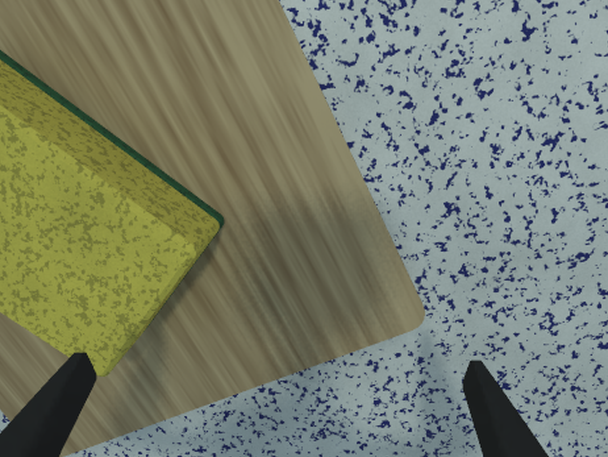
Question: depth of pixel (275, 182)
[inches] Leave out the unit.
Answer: 7

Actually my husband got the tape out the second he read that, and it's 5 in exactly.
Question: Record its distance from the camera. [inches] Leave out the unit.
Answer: 5

